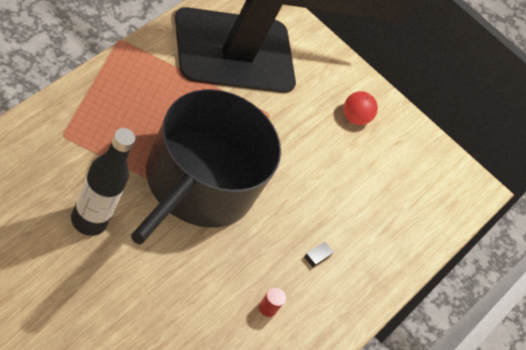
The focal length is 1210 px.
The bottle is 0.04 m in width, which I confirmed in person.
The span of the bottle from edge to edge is 0.04 m.
